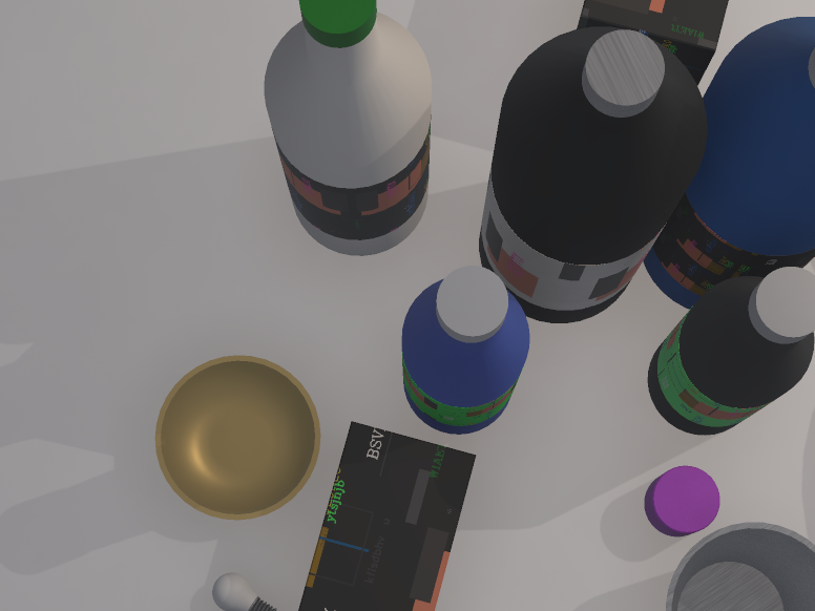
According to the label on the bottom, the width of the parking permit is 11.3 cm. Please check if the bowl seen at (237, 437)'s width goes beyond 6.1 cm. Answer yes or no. Yes
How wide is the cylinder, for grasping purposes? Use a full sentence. The span of the cylinder from edge to edge is 4 cm.
